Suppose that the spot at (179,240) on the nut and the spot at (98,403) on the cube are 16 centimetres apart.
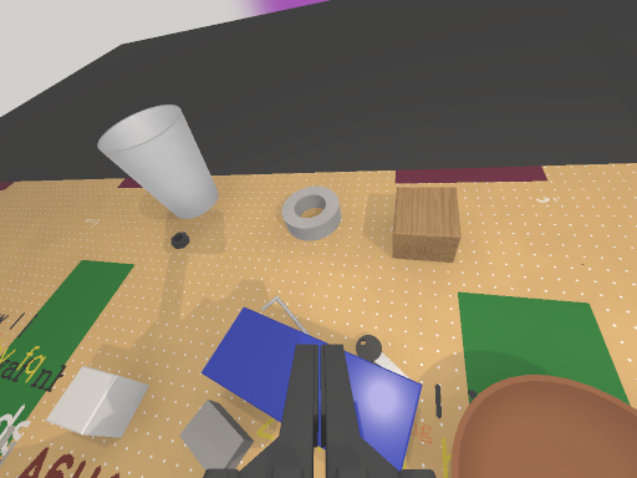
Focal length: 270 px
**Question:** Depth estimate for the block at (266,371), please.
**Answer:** Roughly 16 centimetres.

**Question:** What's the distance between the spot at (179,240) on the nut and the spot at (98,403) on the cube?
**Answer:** 16 centimetres.

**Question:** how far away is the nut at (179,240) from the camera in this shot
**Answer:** Roughly 30 centimetres.

